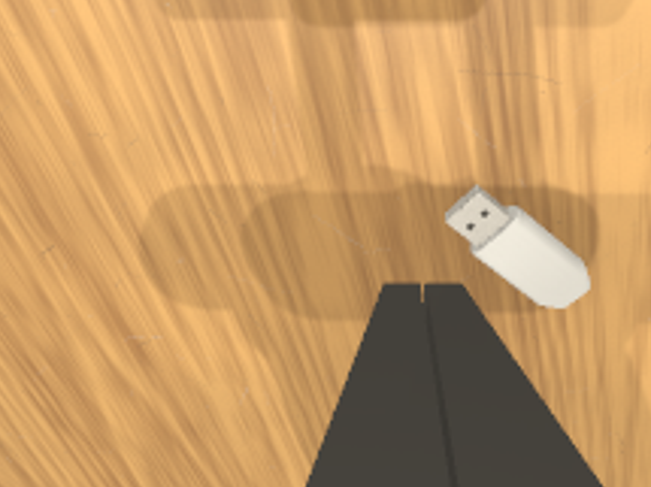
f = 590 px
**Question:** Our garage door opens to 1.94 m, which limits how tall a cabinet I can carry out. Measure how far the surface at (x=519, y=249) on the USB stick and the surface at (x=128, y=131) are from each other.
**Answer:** around 0.1 m

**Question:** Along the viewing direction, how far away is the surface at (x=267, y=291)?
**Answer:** around 0.18 m

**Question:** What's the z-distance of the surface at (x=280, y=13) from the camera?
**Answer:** around 0.13 m

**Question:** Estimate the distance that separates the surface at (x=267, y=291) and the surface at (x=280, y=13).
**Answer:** around 0.08 m

